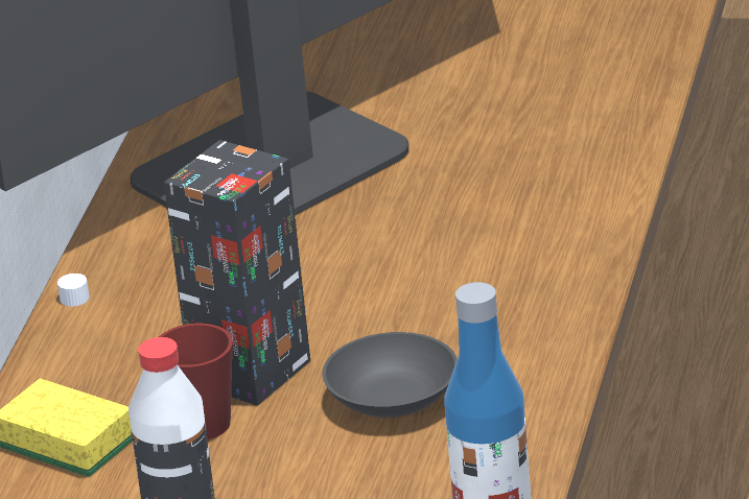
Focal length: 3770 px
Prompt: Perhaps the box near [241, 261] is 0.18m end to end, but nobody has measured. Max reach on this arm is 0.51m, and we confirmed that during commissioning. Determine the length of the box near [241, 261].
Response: Approx. 0.22m

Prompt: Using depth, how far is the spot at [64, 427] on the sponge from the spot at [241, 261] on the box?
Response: Approx. 0.2m

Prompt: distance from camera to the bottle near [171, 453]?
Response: Approx. 2.93m

